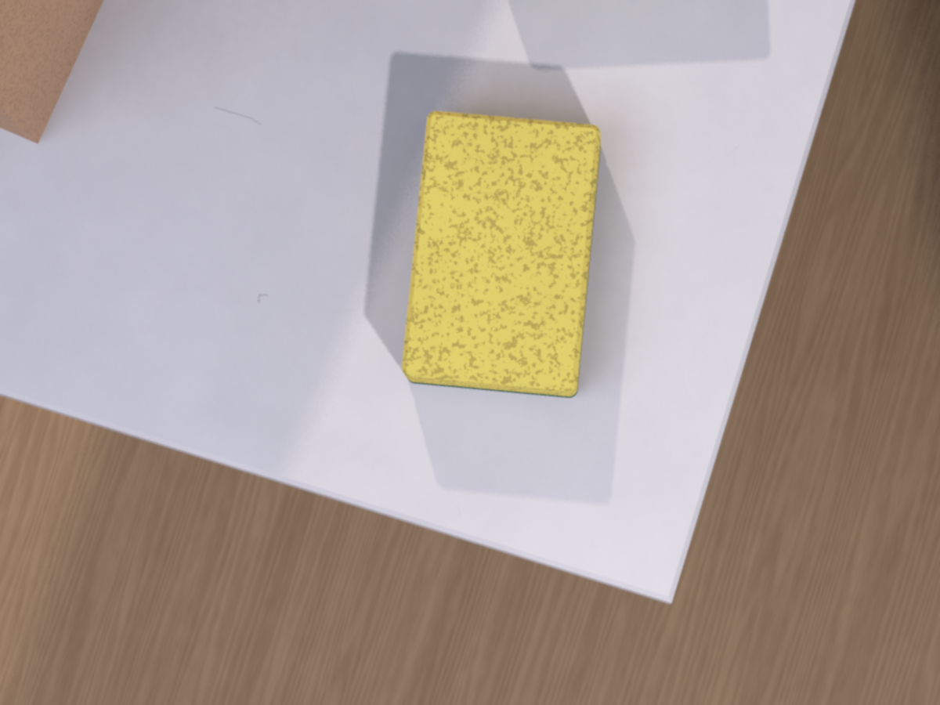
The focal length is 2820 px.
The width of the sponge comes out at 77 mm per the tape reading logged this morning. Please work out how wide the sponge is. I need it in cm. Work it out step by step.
Actual span ~ 7.7 cm (given)
There's nothing to calculate: the width is 7.7 cm.
